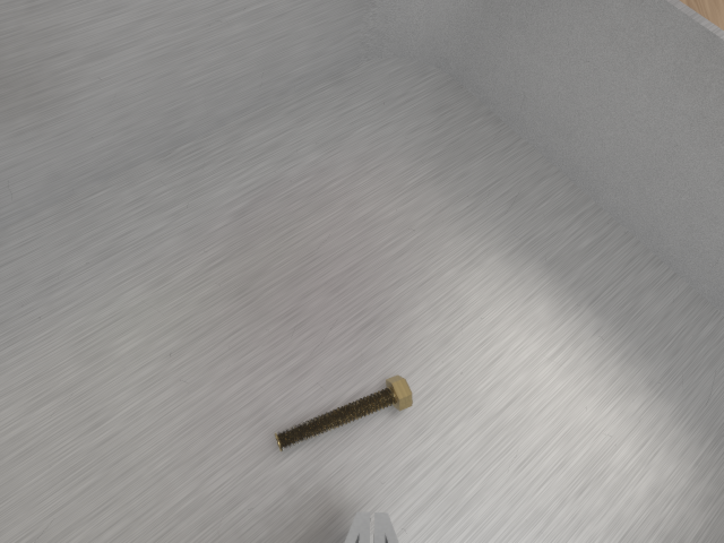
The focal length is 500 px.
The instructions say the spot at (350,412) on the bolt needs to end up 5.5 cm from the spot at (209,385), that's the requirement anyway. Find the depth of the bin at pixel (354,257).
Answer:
Approximately 18.6 cm.
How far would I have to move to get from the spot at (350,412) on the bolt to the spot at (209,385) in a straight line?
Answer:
Straight line: 4.5 cm.
